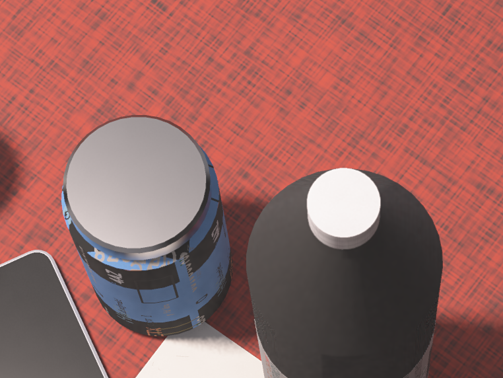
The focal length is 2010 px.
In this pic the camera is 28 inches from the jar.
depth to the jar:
28 inches
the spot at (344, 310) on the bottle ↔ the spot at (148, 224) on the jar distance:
5 inches
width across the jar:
2 inches
